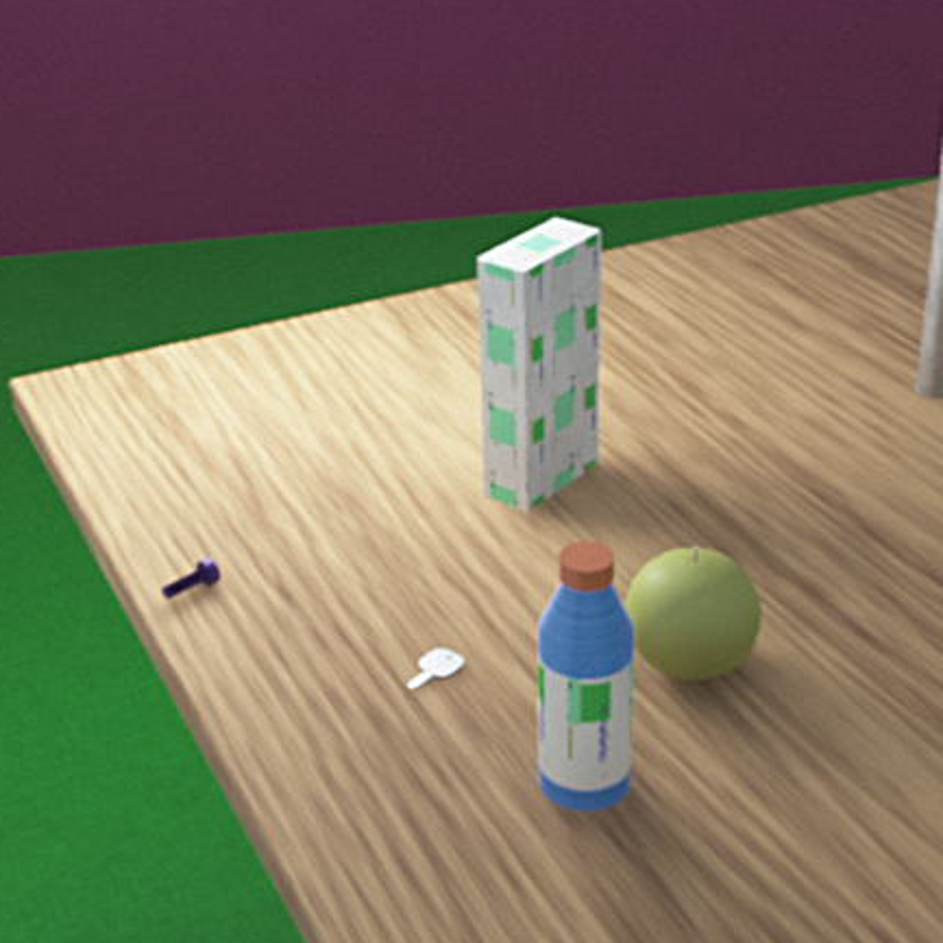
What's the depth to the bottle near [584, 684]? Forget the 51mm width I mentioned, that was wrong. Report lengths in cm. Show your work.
True size ≈ 5.1 cm
Opposite edges: (539, 676), (632, 676)
Size in pixels = 632 − 539 = 93 px
Focal length ≈ 1740 px
Distance from the camera = focal length × true size ÷ size in pixels = 1740 × 5.1 ÷ 93 = 95.4 cm
